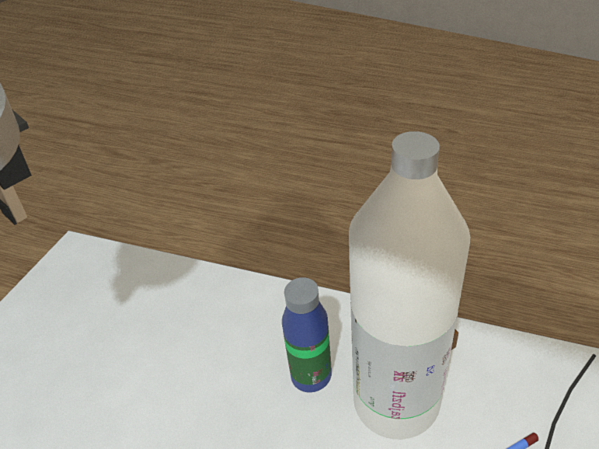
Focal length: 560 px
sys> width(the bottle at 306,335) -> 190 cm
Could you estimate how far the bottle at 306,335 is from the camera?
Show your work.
190 cm can't be right, so I'll go by the picture.
Real span ≈ 4.1 cm
Opposite edges: (283, 337), (328, 332)
Span in pixels = √((328 − 283)² + (337 − 332)²) = 45 px
Distance = focal length × real span / span in pixels = 560 × 4.1 / 45 = 51.0 cm
